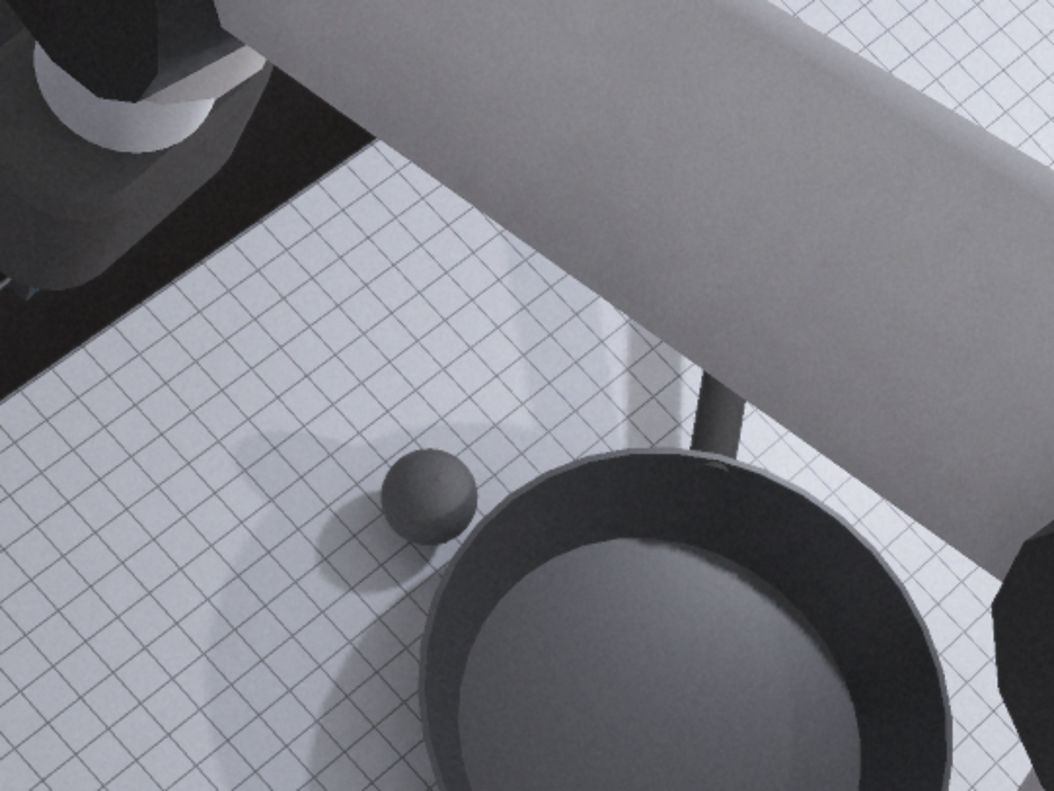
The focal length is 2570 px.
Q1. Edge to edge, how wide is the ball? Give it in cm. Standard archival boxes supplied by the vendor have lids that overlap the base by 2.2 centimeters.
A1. 4.1 centimeters

